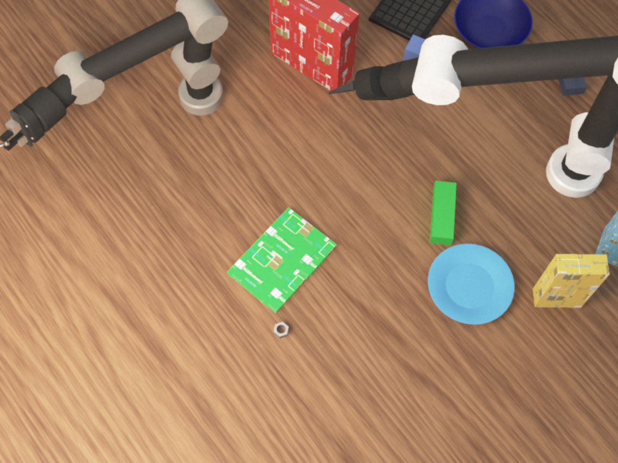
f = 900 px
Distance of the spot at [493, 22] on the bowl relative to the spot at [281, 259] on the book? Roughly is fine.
0.7m

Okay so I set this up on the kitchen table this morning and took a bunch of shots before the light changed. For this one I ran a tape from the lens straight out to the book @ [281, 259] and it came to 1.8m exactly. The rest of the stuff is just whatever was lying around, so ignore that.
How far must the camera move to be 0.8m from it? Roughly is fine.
1m

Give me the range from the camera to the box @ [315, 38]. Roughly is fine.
1.8m

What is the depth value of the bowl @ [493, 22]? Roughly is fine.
2.1m

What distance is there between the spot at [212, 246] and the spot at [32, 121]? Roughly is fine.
0.4m

